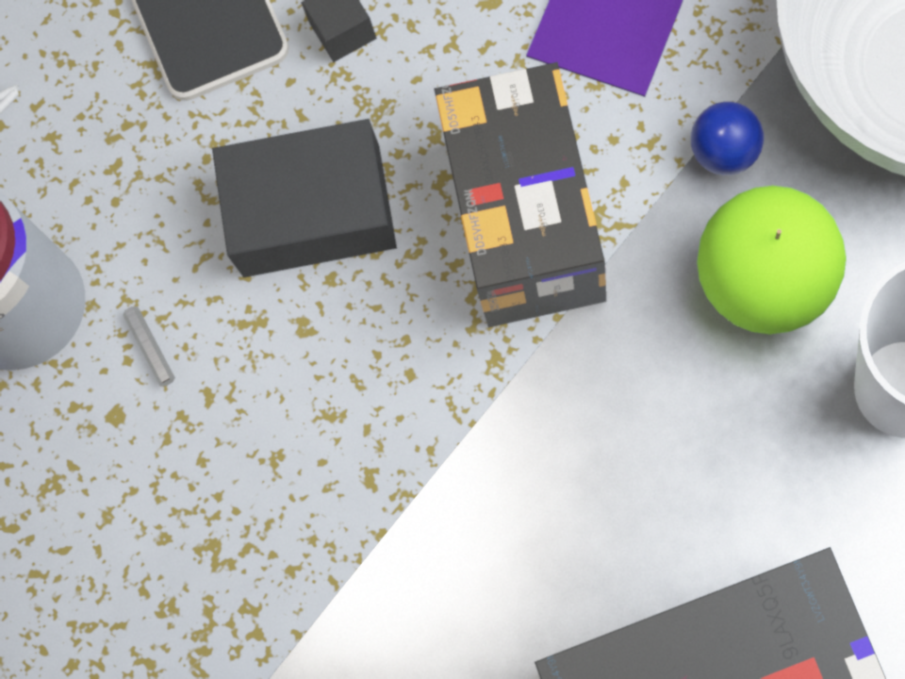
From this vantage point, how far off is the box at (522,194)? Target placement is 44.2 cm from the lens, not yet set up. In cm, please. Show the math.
Actual size ~ 13.0 cm
Edge pixels: (496, 75), (549, 314)
Size in the image = sqrt((549 - 496)**2 + (314 - 75)**2) = 245 px
Focal length ~ 1640 px
Depth = focal length * actual size / size in the image = 1640 * 13.0 / 245 = 87.0 cm
